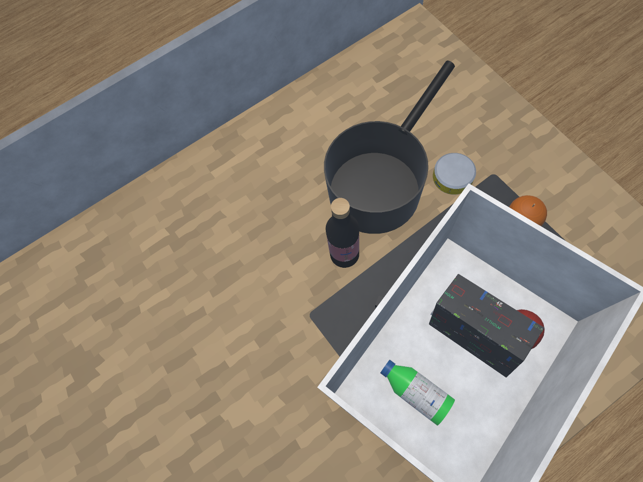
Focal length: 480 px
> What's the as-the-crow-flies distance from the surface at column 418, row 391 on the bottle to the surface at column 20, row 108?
213.5 cm
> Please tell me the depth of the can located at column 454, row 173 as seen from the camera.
99.7 cm
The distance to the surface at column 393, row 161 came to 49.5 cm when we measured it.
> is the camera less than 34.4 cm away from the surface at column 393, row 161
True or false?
False
